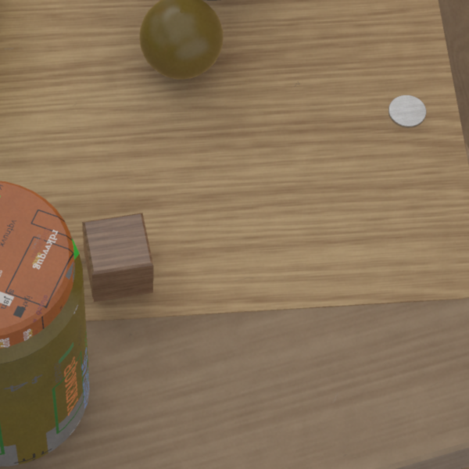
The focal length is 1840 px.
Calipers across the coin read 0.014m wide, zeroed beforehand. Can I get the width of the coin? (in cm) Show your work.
Real span = 1.4 cm (given)
There's nothing to calculate: the width is 1.4 cm.
